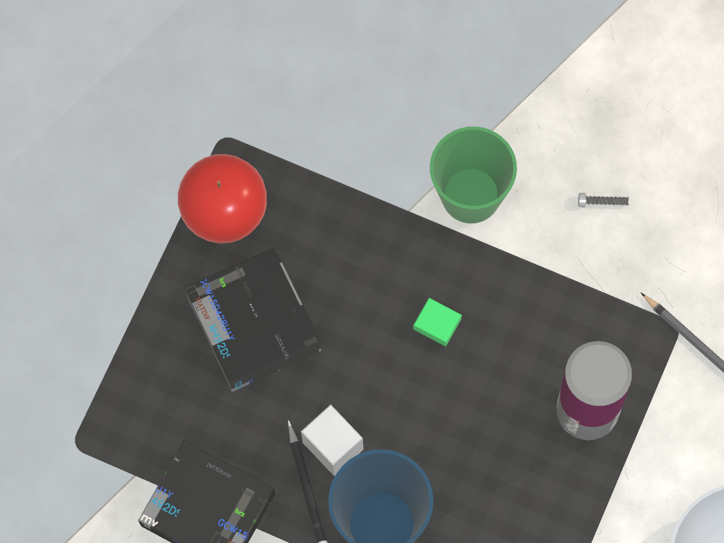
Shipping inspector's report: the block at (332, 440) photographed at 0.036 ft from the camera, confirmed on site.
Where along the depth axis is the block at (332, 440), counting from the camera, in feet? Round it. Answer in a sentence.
0.036 ft can't be right. It looks like about 7 ft.
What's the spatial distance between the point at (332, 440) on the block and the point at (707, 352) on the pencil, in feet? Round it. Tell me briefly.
~1 ft
